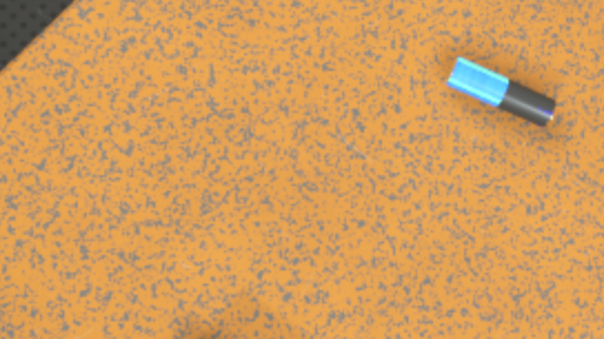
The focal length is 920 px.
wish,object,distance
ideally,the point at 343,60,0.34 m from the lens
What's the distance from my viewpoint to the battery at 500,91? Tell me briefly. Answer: Looks like 0.402 m.
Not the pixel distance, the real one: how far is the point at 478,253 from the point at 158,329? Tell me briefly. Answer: roughly 0.141 m
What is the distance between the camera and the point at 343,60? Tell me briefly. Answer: Looks like 0.414 m.
